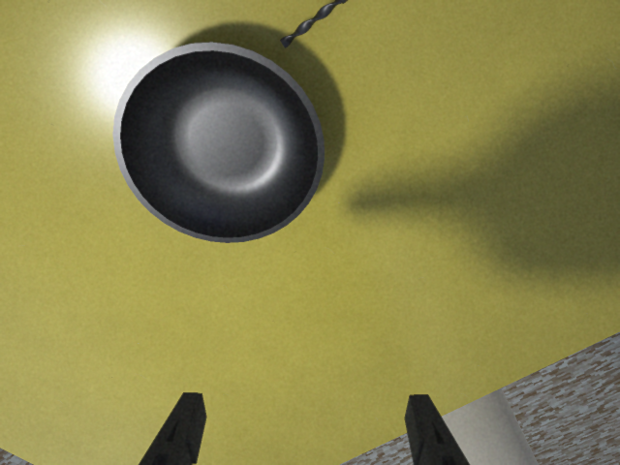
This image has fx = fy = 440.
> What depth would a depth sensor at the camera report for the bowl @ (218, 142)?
Close to 21.1 cm.
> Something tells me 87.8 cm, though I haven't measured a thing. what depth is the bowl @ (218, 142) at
The camera is 21.1 cm from the bowl @ (218, 142).
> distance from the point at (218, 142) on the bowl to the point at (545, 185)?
Just about 17.1 cm.
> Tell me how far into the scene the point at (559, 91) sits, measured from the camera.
About 20.6 cm from the camera.
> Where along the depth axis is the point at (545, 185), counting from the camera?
Its depth is about 23.1 cm.
